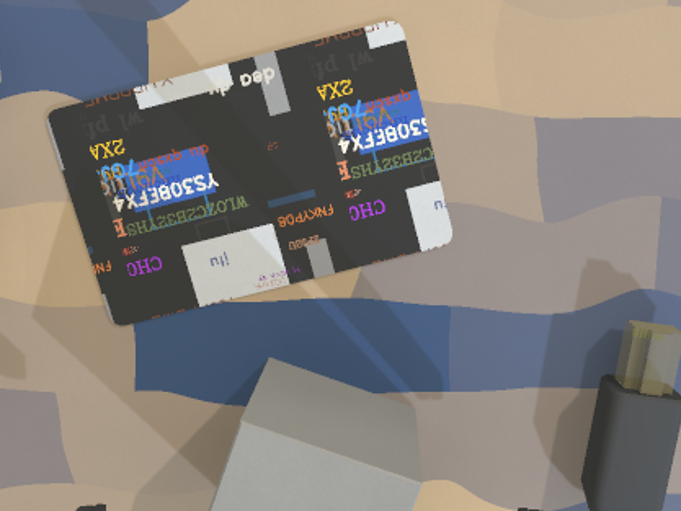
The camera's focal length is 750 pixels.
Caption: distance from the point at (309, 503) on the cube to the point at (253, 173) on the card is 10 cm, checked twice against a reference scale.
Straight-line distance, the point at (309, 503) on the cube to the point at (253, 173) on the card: 10 cm.
